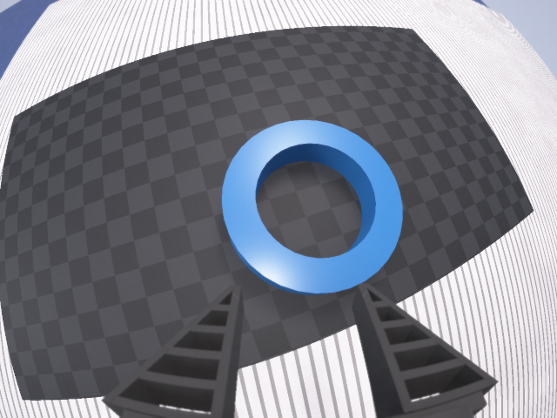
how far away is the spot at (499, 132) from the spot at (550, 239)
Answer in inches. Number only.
5.6
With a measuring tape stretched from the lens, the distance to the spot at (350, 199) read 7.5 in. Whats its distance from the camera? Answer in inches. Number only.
7.5
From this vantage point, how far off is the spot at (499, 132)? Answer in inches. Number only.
9.6
